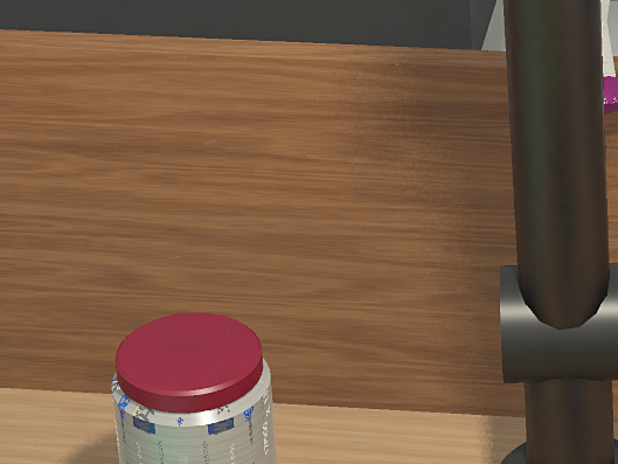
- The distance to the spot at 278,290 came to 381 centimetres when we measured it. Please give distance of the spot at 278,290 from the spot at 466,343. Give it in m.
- roughly 0.17 metres
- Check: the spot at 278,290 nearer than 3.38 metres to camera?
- no
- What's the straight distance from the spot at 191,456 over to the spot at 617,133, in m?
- roughly 0.55 metres
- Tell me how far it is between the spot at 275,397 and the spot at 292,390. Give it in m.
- roughly 0.02 metres
